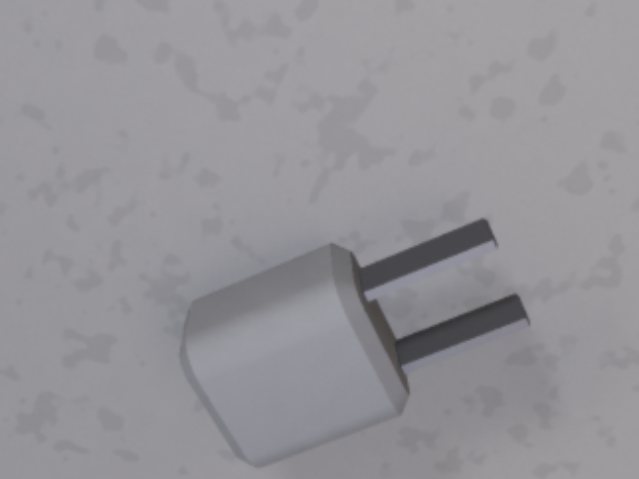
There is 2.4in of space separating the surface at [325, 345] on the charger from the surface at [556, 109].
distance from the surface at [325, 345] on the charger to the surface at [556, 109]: 2.4in
